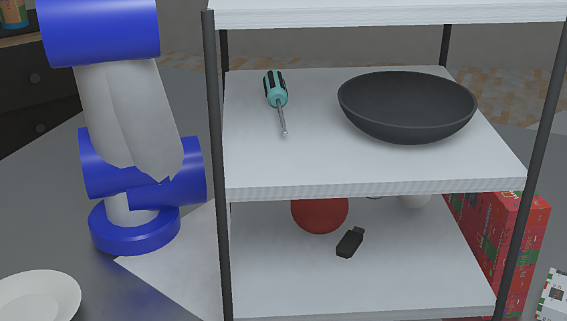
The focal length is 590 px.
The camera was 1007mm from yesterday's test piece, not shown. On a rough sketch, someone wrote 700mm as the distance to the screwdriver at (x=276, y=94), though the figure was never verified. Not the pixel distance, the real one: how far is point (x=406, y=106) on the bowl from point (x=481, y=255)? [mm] ~270mm
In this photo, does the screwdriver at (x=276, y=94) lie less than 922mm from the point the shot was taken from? Yep
